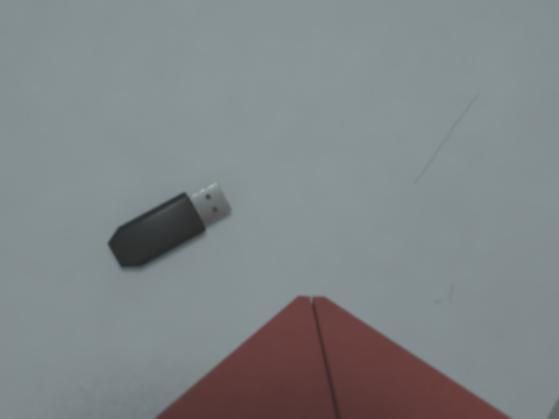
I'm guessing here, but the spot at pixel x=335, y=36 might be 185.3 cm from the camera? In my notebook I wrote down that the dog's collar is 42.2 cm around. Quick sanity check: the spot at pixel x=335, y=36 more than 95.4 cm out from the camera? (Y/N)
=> N
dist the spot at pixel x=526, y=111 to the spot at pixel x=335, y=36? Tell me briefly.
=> approx 8.8 cm
